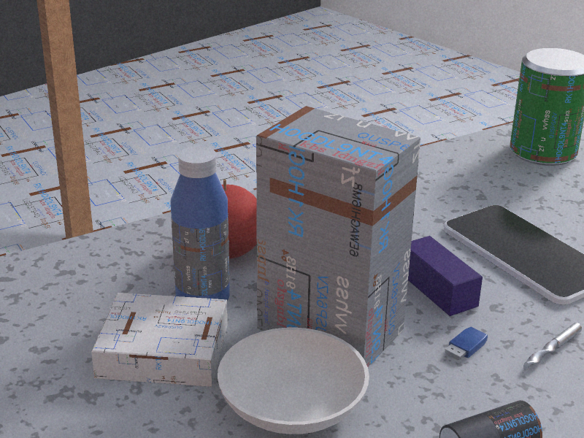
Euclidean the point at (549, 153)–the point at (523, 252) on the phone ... 0.2 meters.
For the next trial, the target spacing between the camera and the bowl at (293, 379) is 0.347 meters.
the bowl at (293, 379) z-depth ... 0.708 meters.
